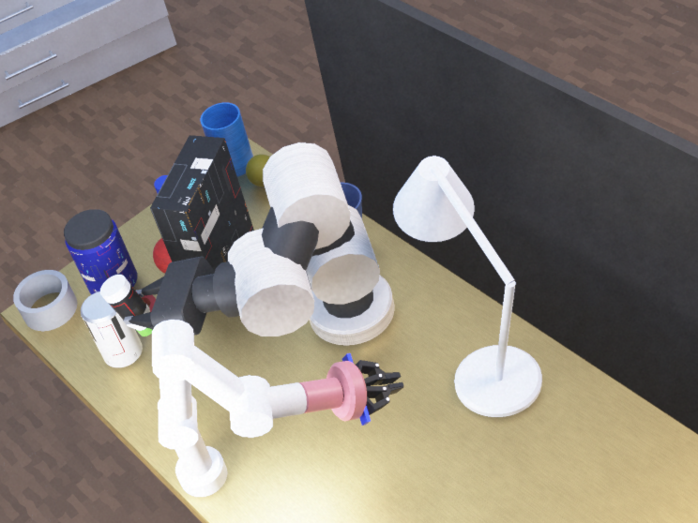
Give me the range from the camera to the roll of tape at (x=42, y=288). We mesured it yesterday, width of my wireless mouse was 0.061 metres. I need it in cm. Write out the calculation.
Real span ~ 9.5 cm
Edges: (19, 313), (70, 287)
Apparent span = sqrt((70 - 19)**2 + (313 - 287)**2) = 57 px
Focal length ~ 1180 px
Depth = focal length * real span / apparent span = 1180 * 9.5 / 57 = 196.7 cm
